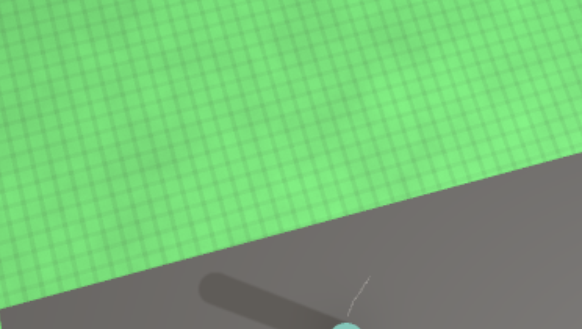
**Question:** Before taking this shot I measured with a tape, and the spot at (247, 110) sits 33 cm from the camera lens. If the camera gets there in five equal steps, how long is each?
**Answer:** 6.6 cm

